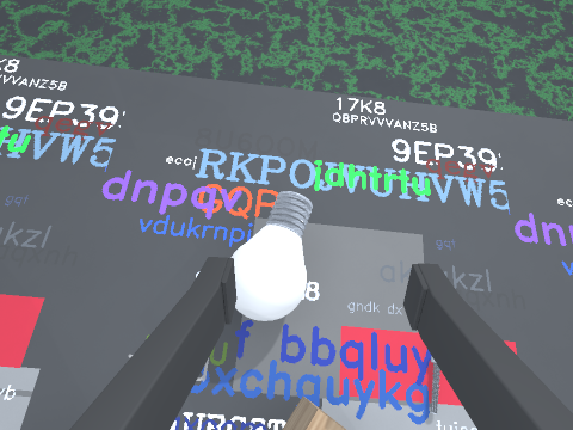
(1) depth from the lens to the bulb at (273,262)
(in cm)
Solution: 19.9
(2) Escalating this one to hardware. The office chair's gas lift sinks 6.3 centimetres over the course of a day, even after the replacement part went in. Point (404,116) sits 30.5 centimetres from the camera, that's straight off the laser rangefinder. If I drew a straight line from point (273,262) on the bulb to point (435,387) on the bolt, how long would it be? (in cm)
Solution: 12.9
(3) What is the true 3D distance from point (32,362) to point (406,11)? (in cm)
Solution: 190
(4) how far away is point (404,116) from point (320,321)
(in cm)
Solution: 18.8
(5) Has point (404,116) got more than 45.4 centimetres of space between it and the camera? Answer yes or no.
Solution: No
